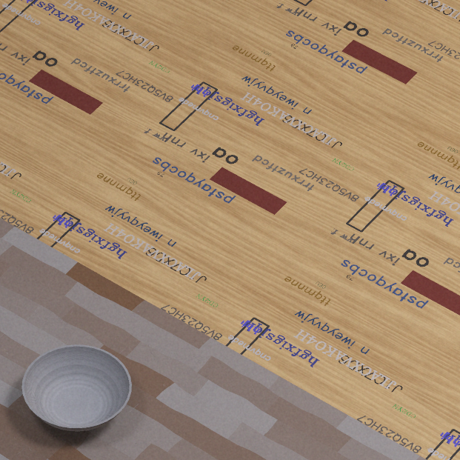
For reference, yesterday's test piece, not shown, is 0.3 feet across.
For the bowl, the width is 0.5 feet.
